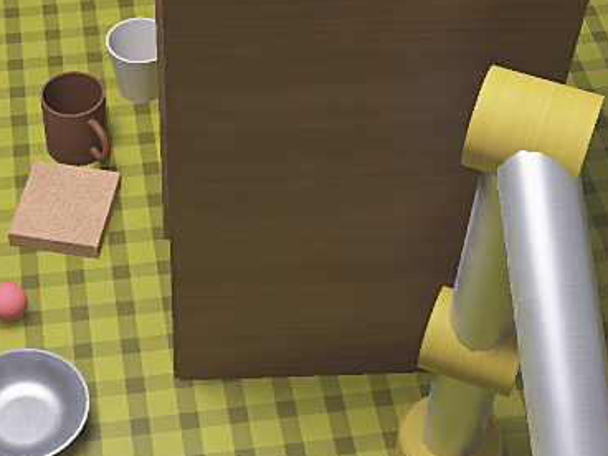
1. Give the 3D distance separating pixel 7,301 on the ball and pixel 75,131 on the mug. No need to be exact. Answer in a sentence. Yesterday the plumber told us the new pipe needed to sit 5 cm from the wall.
A straight line from pixel 7,301 on the ball to pixel 75,131 on the mug would be 24 cm long.
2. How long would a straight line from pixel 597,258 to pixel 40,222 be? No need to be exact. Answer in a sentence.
The 3D distance between pixel 597,258 and pixel 40,222 comes to 64 cm.
